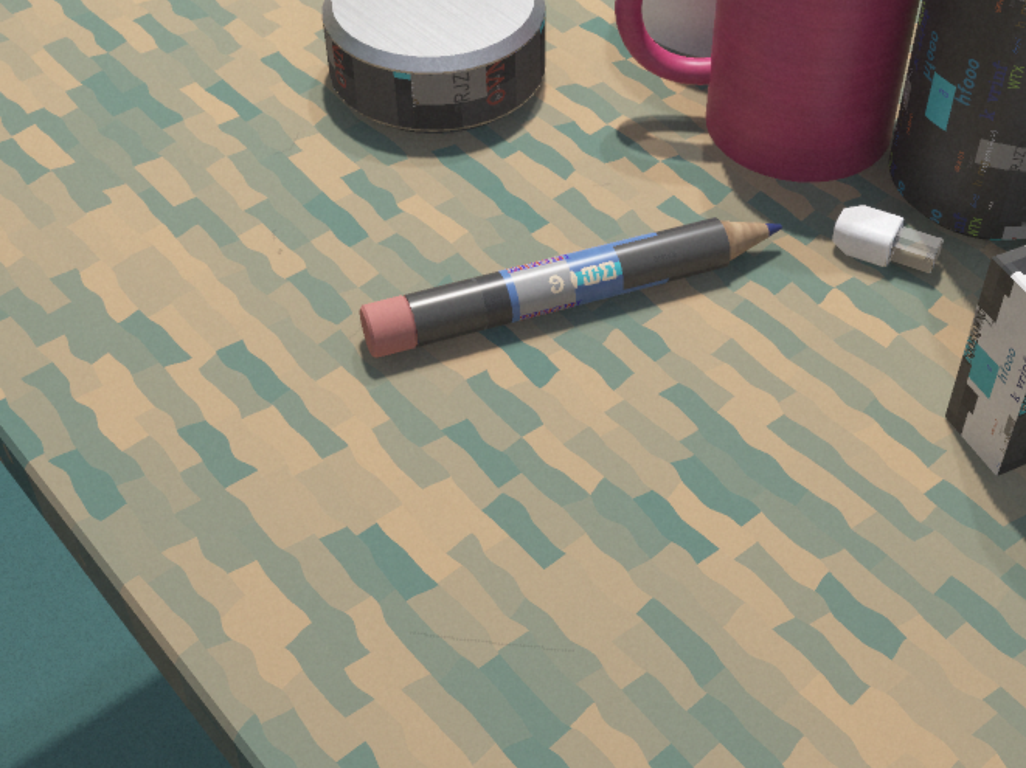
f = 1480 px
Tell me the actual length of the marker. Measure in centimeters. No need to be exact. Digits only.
15
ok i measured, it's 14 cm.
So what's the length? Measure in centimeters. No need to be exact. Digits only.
14
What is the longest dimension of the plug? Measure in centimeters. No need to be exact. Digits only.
3
